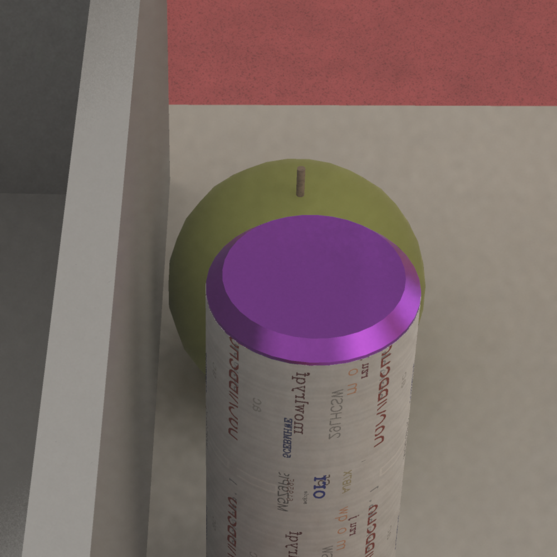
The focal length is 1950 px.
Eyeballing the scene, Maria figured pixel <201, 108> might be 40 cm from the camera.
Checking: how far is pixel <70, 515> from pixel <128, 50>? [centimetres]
15 cm
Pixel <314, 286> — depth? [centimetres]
47.4 cm
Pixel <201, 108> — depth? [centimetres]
74.5 cm
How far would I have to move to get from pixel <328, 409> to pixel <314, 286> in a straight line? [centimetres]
3 cm
